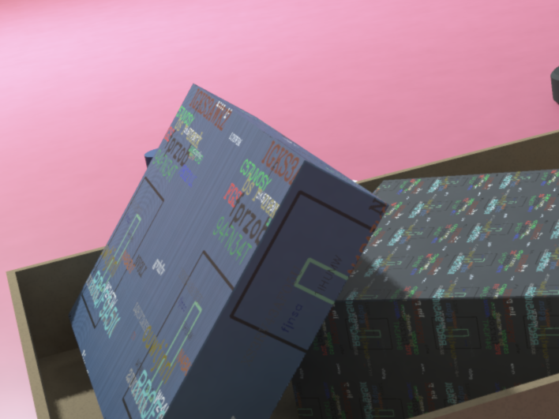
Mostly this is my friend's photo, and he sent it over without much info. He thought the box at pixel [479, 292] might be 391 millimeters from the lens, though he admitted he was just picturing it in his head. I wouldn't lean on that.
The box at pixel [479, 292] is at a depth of 687 millimeters.
